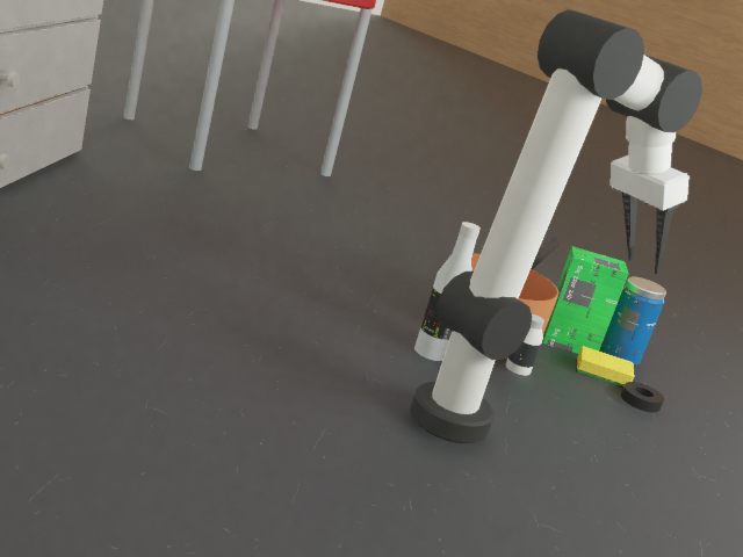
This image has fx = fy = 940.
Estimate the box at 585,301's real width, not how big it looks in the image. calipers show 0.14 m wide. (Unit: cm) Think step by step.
Physical span ≈ 14.0 cm, as given
There's nothing to calculate: the width is 14.0 cm.
